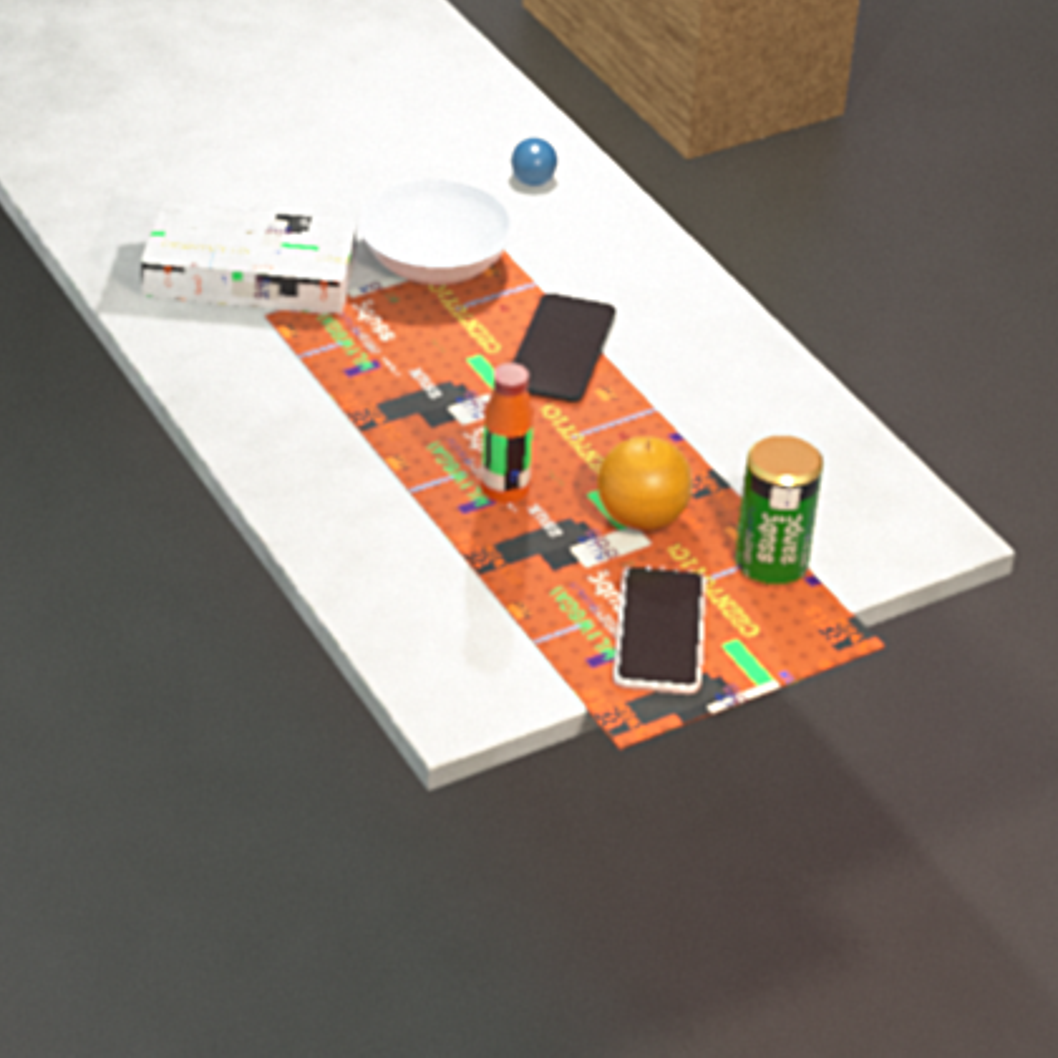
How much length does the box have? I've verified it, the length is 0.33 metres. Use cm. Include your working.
True size ≈ 33.0 cm (from the question)
So the length is 33.0 cm.
